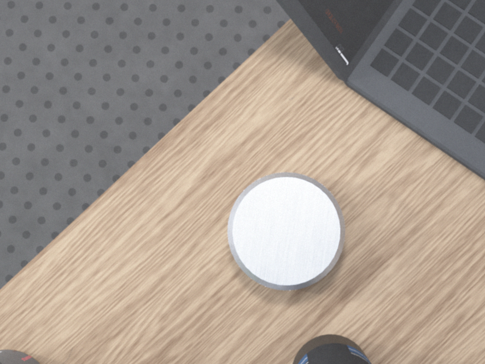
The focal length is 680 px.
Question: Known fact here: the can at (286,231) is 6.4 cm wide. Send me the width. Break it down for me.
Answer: Real size ≈ 6.4 cm (from the question)
Answer: 6.4 cm
